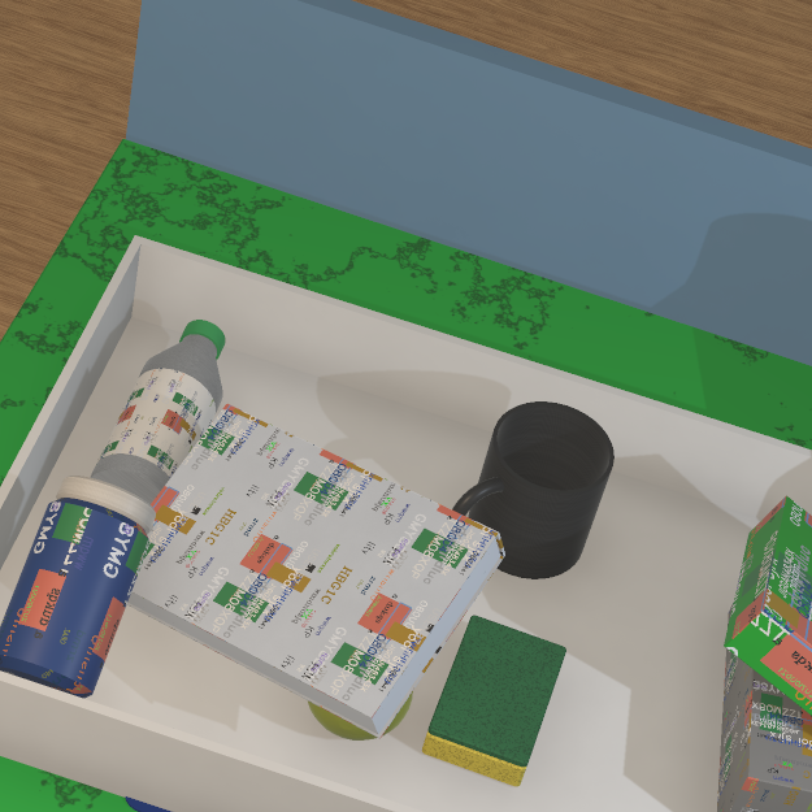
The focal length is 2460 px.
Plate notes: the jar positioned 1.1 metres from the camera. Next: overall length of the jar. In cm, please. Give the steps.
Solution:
Distance from the camera = 110.0 cm (from the question)
Edges: (38, 682), (112, 485)
Apparent span = √((112 − 38)² + (682 − 485)²) = 210 px
Actual span = distance from the camera × apparent span ÷ focal length = 110.0 × 210 ÷ 2460 = 9.4 cm
